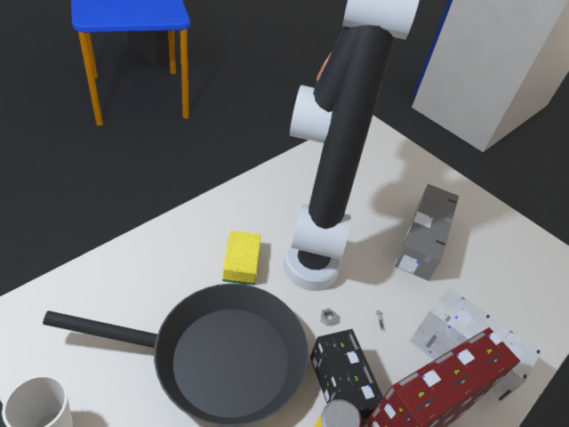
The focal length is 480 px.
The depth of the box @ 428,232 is 0.94 meters.
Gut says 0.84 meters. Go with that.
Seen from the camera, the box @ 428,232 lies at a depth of 0.94 meters.
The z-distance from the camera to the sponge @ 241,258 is 0.87 meters.
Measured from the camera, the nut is 0.85 meters away.
